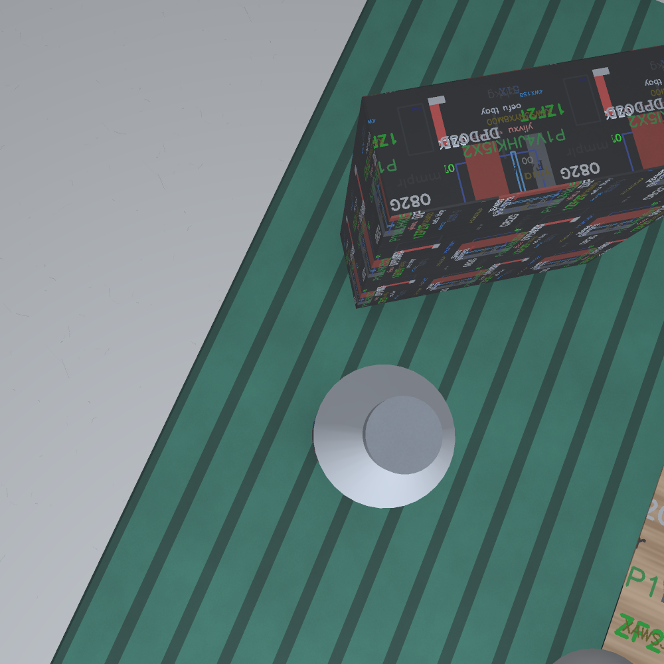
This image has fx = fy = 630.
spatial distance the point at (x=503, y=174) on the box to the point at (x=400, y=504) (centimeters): 15.7
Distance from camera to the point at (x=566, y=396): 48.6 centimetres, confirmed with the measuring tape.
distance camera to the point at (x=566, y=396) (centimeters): 48.6
